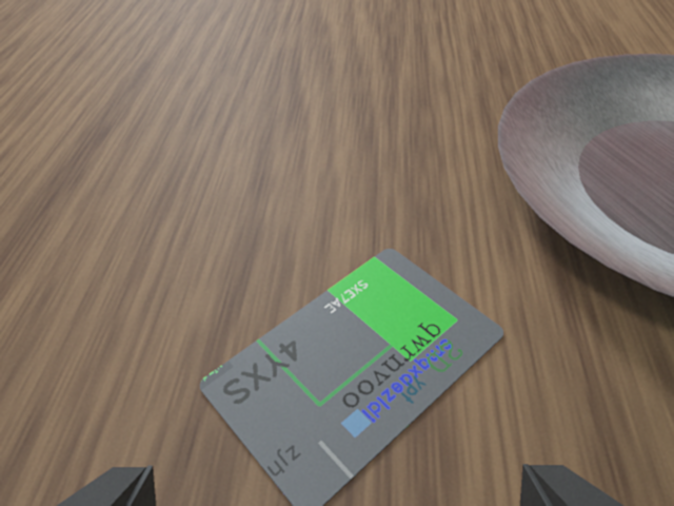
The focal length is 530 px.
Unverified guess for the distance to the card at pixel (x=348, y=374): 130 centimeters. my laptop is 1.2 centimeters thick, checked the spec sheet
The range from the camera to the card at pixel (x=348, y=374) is 16.7 centimeters.
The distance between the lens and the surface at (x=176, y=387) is 16.7 centimeters.
